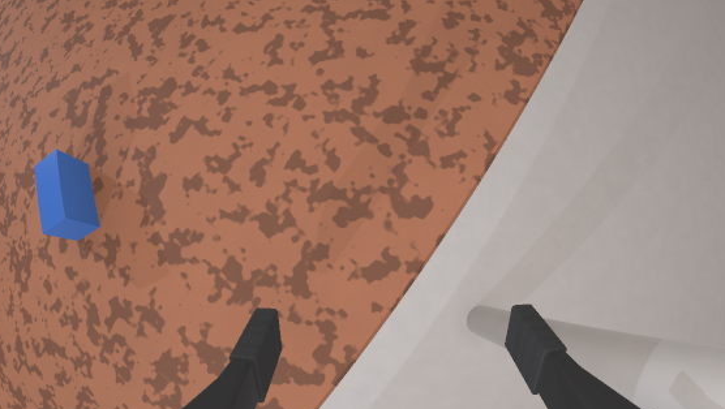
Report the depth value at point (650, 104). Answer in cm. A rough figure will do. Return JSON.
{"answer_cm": 116}
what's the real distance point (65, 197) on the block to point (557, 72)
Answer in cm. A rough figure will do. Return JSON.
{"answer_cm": 145}
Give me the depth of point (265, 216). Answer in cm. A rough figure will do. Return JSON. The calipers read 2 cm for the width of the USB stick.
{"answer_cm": 18}
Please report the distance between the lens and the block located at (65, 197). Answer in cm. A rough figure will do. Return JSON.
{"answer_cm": 15}
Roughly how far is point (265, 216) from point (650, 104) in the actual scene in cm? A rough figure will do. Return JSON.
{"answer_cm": 164}
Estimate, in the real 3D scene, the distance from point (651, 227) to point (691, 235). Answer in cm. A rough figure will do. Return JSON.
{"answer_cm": 26}
